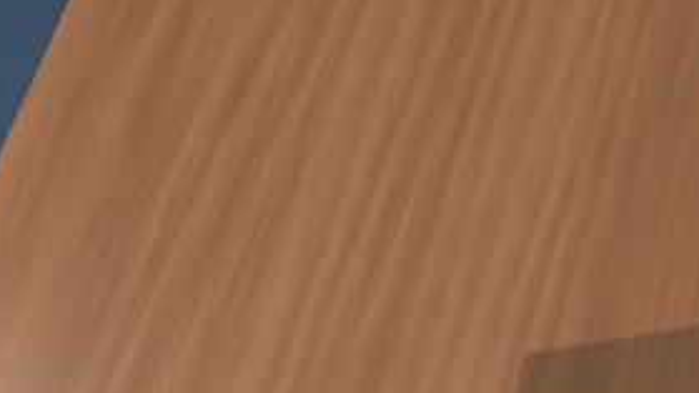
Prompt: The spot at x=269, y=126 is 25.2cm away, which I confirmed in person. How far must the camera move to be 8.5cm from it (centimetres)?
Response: 16.7cm.

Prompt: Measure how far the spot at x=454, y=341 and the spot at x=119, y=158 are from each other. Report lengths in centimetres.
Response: Roughly 13cm.

